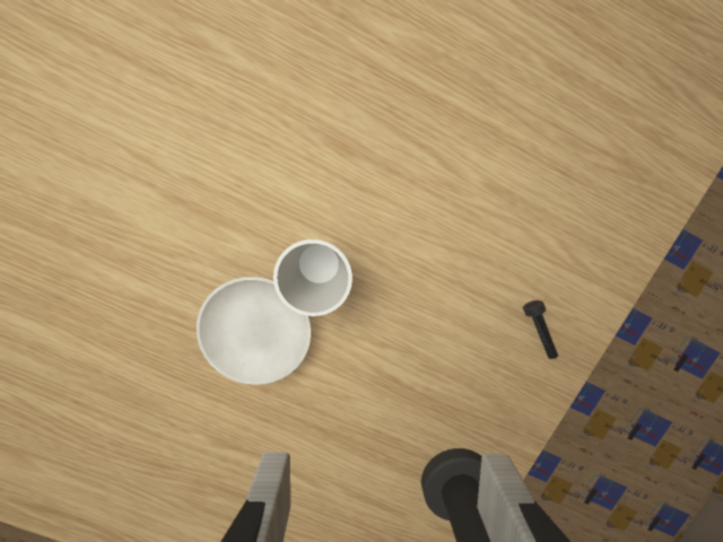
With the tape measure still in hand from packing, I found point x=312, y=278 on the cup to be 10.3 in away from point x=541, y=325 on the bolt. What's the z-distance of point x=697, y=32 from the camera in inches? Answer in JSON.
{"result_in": 15}
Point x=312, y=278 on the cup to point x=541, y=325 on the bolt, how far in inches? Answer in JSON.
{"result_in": 10.3}
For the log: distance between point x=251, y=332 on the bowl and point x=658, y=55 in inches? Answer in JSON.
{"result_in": 20.5}
